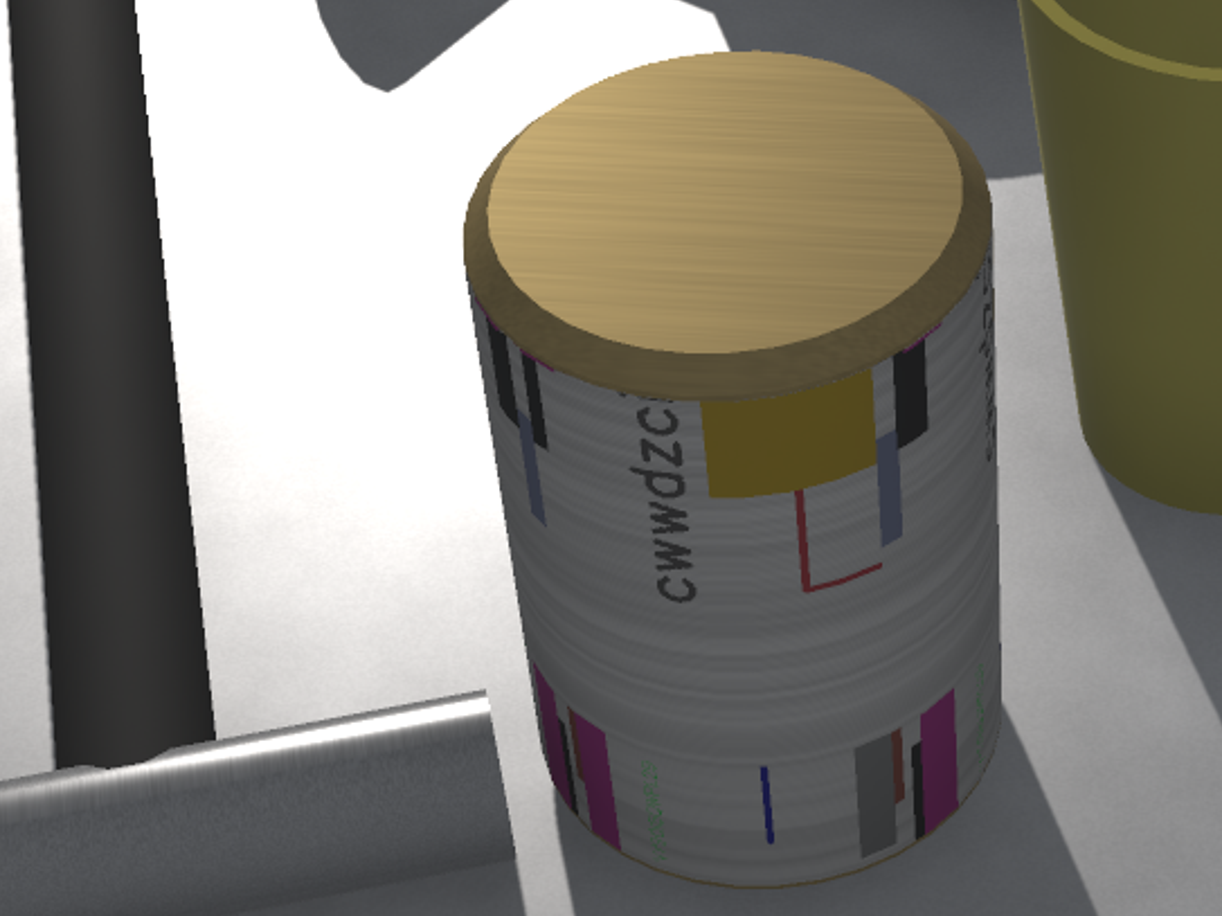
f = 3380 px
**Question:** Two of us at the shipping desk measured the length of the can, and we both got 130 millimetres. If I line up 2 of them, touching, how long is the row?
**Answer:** 260 millimetres

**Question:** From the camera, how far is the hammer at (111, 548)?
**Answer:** approximately 563 millimetres

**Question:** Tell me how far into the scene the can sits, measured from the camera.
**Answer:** approximately 468 millimetres

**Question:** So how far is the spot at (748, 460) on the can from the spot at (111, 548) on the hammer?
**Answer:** approximately 145 millimetres

